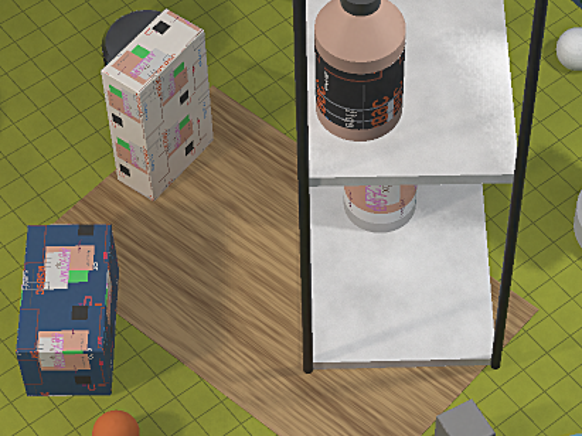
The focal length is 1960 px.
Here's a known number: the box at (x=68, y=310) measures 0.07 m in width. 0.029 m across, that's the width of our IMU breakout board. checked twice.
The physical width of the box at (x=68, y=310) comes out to 0.07 m.
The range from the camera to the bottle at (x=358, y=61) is 1.23 m.
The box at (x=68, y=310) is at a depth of 1.42 m.
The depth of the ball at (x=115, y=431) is 1.4 m.
